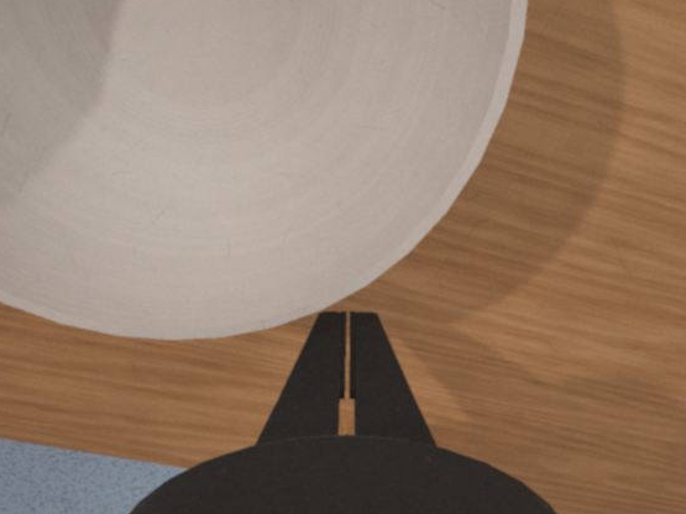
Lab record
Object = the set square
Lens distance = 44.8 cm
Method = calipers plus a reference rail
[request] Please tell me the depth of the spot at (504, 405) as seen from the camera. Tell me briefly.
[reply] Looks like 22.9 cm.
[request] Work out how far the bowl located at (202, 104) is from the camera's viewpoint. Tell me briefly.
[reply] Somewhere near 16.1 cm.
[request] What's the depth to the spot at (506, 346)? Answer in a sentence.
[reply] The depth is 21.3 cm.
